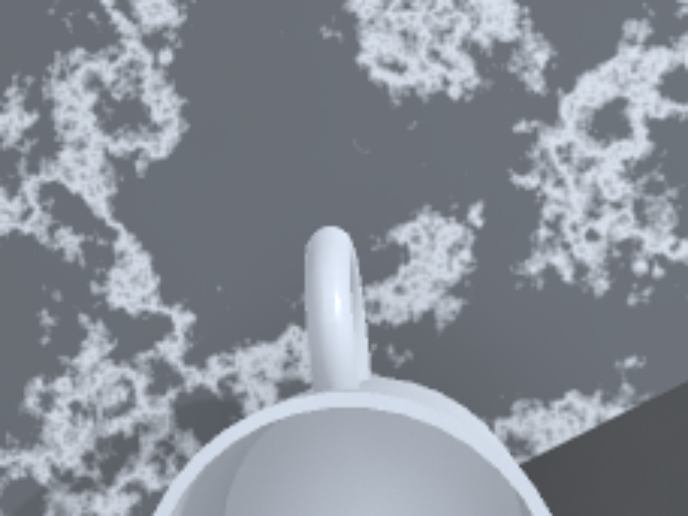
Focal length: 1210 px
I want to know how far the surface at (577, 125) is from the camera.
33.3 centimeters
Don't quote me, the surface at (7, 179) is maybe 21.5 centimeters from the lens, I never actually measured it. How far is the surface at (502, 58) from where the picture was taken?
33.5 centimeters
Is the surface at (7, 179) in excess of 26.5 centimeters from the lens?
yes
